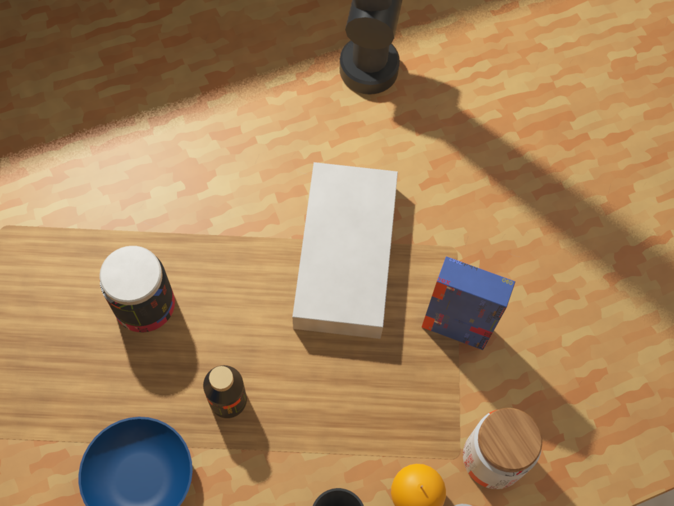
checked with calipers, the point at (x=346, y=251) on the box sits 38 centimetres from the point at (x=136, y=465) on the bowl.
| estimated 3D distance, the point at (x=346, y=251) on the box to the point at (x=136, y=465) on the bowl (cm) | 38 |
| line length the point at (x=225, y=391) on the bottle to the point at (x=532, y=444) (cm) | 36.4 |
